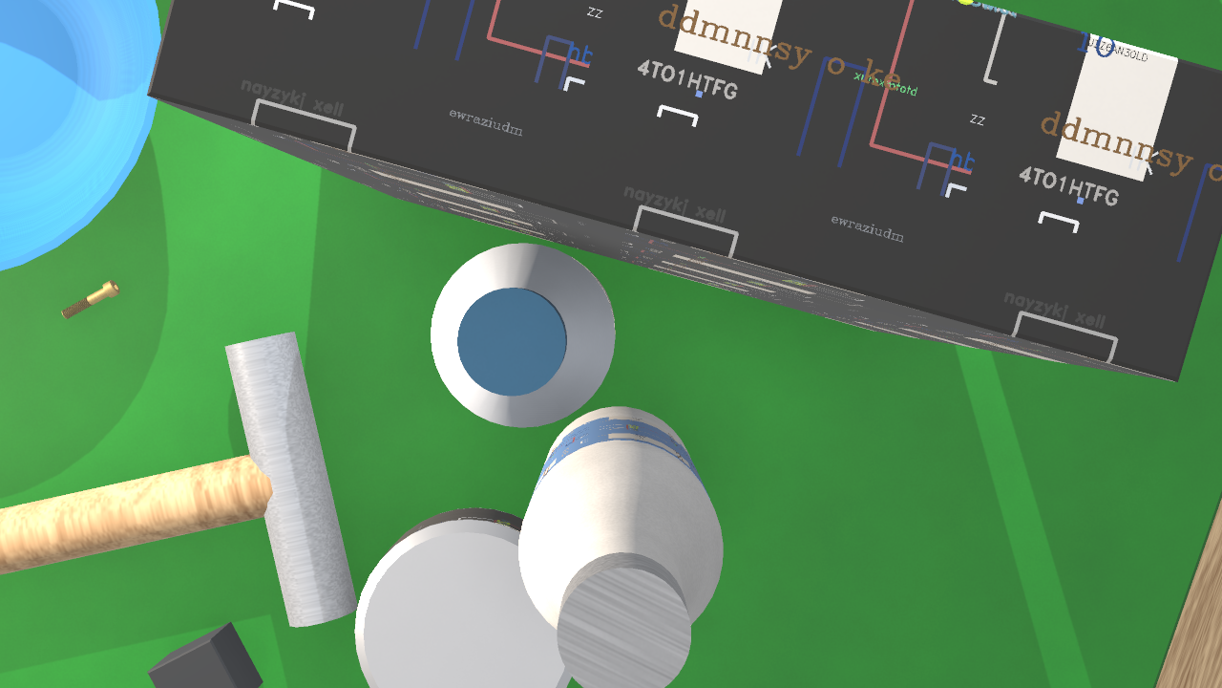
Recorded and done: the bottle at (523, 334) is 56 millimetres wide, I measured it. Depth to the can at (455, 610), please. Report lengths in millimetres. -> 492 millimetres
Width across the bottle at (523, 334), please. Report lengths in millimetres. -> 56 millimetres
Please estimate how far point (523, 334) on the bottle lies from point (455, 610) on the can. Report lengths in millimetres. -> 165 millimetres
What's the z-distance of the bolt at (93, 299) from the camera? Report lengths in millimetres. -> 517 millimetres
